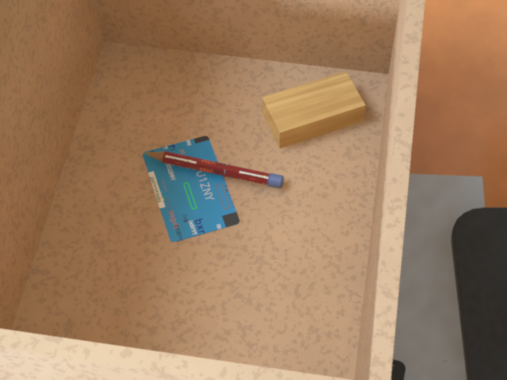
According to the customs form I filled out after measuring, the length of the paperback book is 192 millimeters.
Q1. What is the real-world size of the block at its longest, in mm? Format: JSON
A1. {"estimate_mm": 76}

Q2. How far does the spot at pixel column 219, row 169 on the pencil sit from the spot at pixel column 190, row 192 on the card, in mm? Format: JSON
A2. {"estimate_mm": 28}

